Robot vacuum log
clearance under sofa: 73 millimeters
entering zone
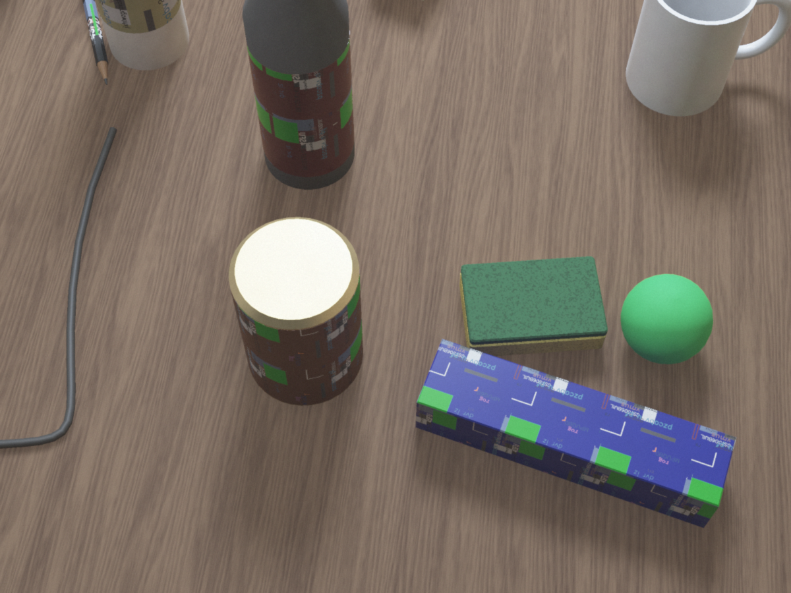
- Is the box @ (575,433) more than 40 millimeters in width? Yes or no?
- Yes
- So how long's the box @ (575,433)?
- Roughly 183 millimeters
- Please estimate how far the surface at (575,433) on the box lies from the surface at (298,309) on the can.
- Roughly 180 millimeters
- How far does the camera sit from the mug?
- Roughly 796 millimeters
